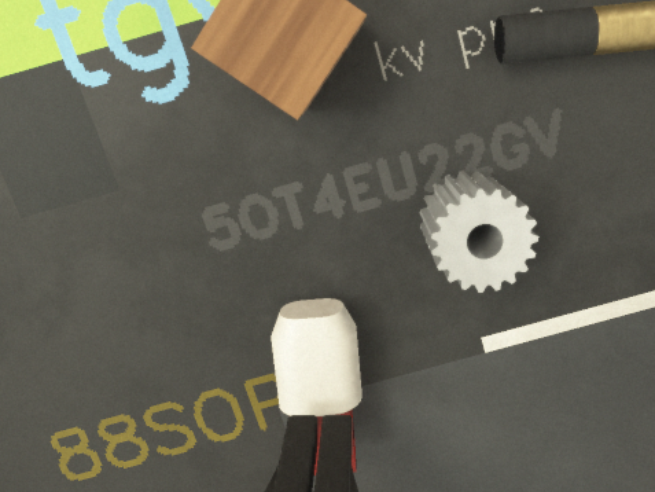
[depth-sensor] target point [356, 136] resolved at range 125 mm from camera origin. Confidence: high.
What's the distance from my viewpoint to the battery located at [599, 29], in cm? Relative to the camera, the battery located at [599, 29] sits at a depth of 10.8 cm.
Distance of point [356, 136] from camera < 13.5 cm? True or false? true
